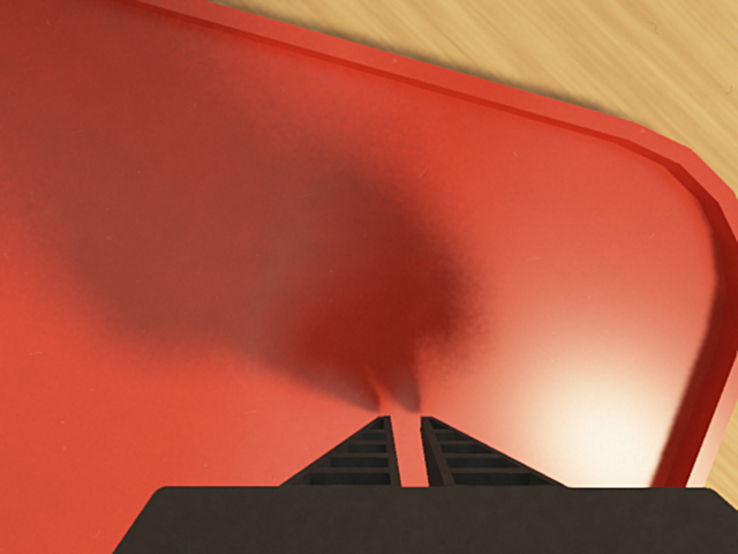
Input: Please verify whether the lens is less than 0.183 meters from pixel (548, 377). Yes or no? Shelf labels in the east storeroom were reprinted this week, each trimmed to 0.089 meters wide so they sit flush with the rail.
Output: Yes
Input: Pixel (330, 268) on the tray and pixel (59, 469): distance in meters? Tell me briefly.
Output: Roughly 0.092 meters.
